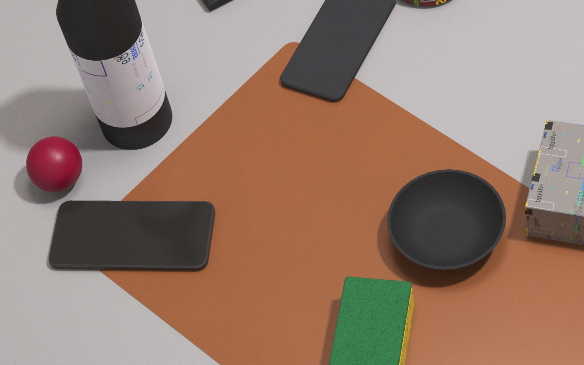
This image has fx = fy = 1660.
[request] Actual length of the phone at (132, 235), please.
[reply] Approximately 0.16 m
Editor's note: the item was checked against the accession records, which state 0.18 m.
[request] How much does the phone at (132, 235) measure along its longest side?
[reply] 0.18 m
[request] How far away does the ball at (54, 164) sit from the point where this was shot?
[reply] Approximately 1.85 m
